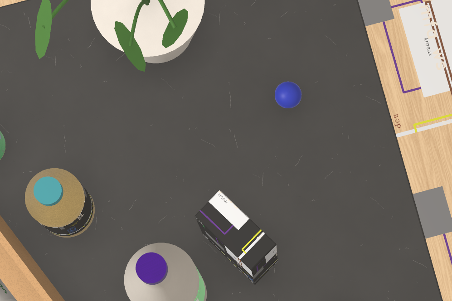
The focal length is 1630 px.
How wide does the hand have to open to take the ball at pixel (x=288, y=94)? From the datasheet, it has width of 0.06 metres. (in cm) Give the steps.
Physical size ≈ 6.0 cm (from the question)
So the width is 6.0 cm.
